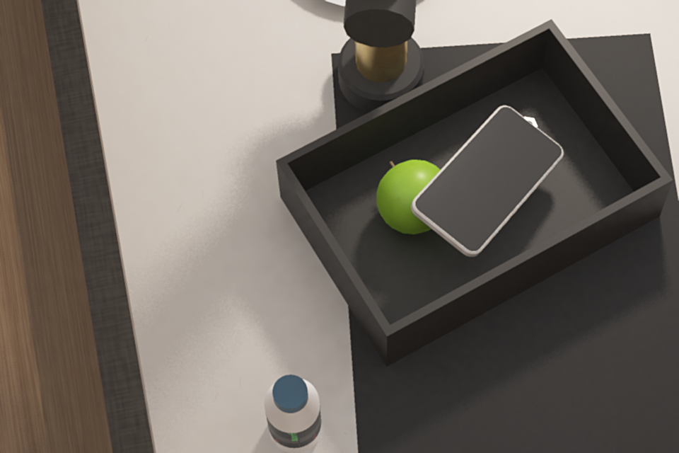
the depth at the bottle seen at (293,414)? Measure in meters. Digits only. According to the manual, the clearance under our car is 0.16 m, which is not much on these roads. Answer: 1.35
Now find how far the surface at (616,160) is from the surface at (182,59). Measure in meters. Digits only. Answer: 0.44
